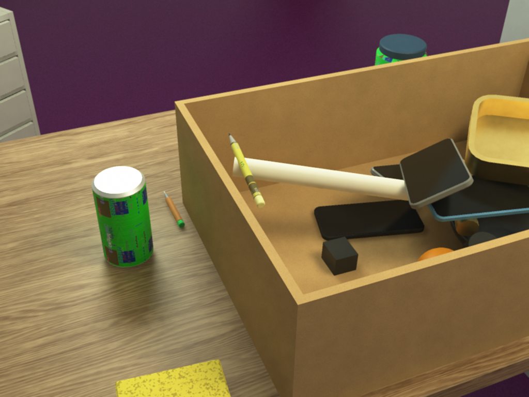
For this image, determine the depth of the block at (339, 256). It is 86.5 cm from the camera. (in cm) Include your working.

Distance from the camera = 86.5 cm (as stated)
There's nothing to calculate: the depth is 86.5 cm.
